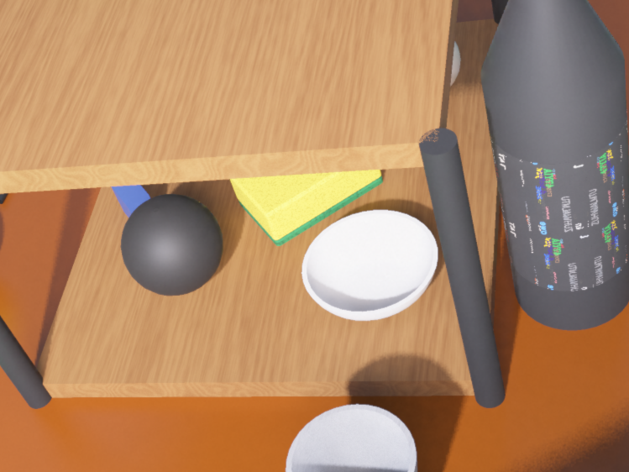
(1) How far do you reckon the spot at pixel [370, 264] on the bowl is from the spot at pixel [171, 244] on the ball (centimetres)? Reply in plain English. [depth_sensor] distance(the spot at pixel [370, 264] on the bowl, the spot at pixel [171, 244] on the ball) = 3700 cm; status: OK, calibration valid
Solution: It looks closer to 14 cm, so I'd double-check that 3700 cm.
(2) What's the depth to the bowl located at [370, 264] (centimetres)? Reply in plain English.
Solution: Close to 78 cm.
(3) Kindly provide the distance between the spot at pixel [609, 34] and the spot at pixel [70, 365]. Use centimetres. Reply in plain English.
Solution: About 42 cm, straight-line.
